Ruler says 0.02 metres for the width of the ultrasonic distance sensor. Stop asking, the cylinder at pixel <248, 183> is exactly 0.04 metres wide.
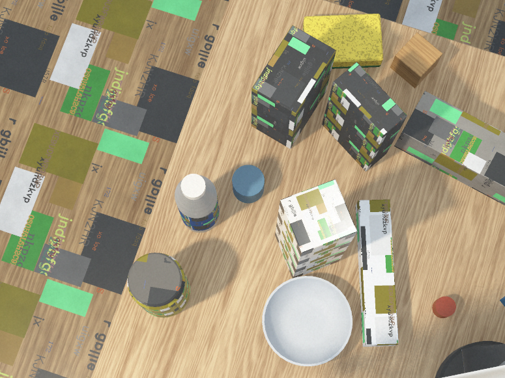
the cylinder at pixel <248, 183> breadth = 0.04 metres
